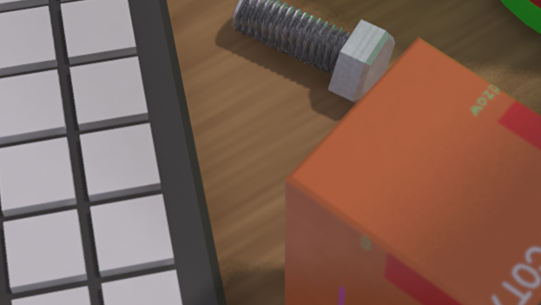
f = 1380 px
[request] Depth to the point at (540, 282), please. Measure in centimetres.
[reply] 21.7 cm.
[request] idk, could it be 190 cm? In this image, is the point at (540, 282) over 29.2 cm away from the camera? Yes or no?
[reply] No.
